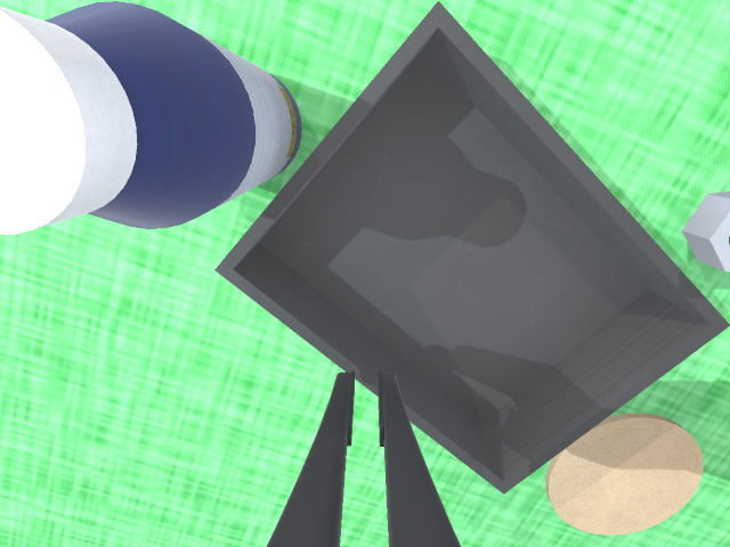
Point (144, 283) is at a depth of 0.2m.
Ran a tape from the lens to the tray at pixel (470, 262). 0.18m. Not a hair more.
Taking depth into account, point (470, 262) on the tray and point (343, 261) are 0.06m apart.
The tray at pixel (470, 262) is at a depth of 0.18m.
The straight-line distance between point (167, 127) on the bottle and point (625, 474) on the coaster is 0.26m.
